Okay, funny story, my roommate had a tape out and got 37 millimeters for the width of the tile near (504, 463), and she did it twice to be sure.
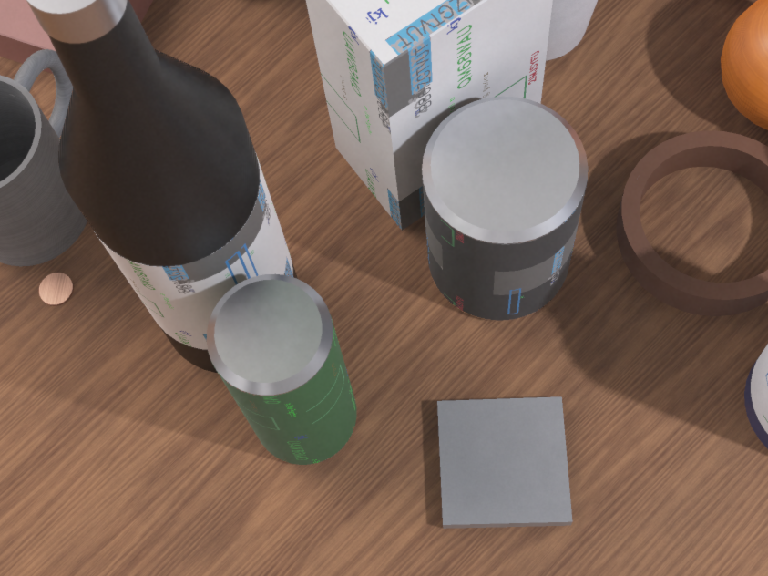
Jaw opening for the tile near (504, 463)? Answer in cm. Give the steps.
Actual span = 3.7 cm (your figure)
No estimate is needed, so the answer is 3.7 cm.
